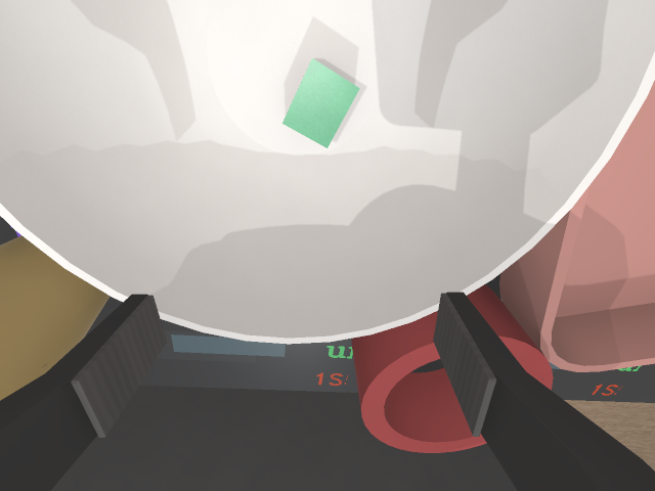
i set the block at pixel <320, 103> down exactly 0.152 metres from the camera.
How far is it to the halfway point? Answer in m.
0.076
